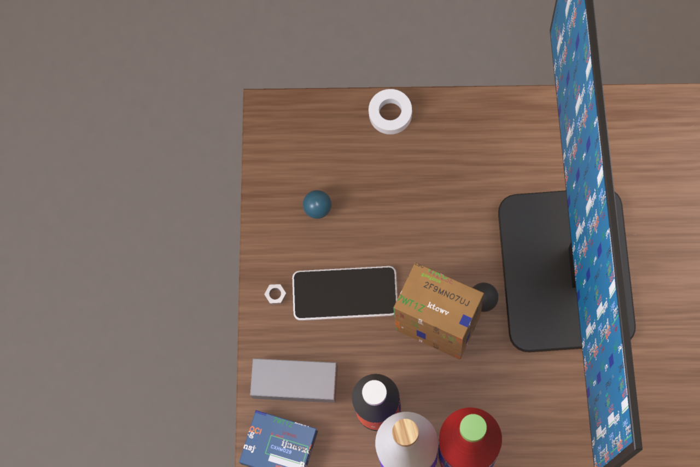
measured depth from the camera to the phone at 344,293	2.06 metres.
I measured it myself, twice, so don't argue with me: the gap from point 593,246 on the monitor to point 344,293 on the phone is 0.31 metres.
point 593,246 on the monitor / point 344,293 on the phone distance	0.31 metres.
